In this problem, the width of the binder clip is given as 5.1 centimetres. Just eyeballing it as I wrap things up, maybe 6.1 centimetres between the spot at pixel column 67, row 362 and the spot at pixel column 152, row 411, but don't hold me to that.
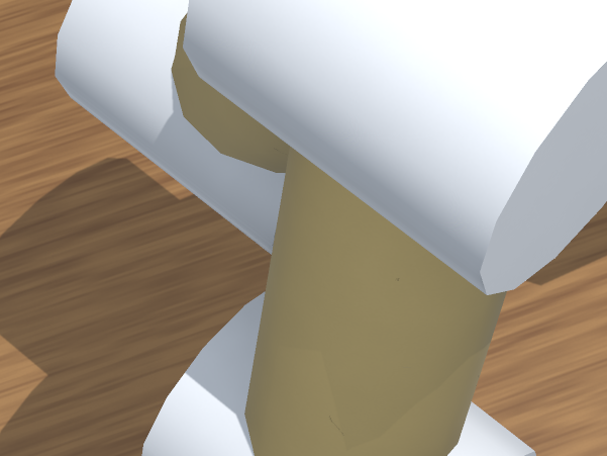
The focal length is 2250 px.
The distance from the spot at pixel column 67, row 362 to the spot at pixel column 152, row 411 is 4.2 centimetres.
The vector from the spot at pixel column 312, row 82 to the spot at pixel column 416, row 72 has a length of 2.8 centimetres.
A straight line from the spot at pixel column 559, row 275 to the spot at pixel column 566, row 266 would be 0.5 centimetres long.
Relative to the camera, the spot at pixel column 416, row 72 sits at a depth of 50.2 centimetres.
